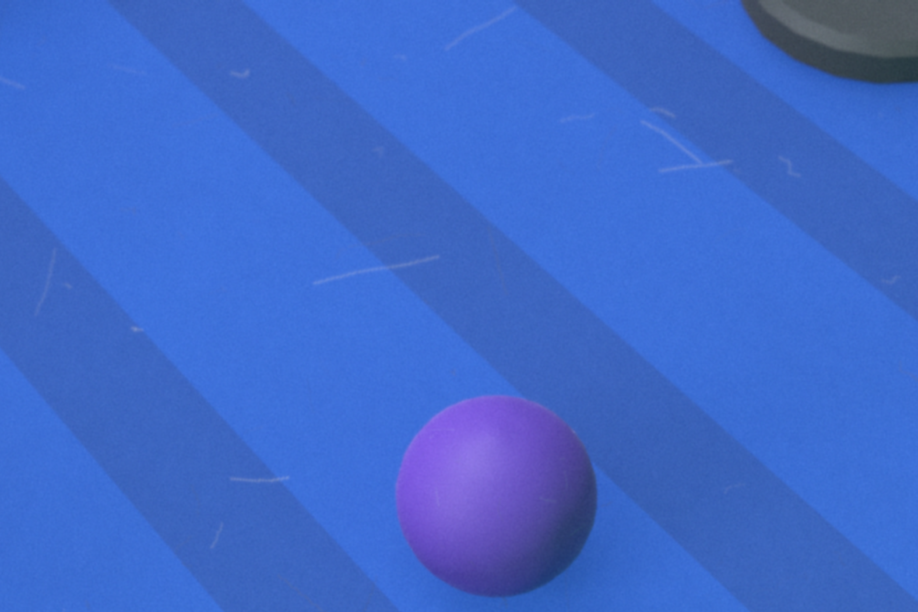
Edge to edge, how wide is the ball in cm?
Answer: 2.7
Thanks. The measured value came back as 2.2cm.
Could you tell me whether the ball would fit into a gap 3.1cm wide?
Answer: yes
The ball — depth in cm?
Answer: 21.9
